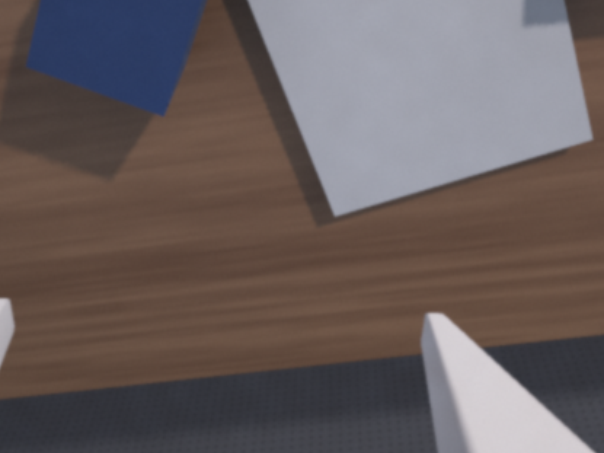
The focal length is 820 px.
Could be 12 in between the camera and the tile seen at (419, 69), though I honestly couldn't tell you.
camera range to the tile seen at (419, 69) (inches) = 10
